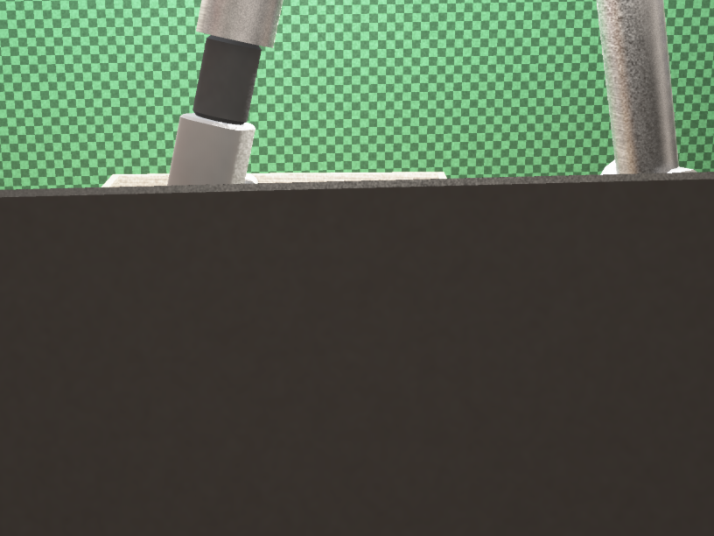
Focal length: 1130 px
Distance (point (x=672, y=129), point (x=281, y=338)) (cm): 56
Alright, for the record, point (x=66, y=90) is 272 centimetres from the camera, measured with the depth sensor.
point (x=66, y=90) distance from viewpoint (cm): 272
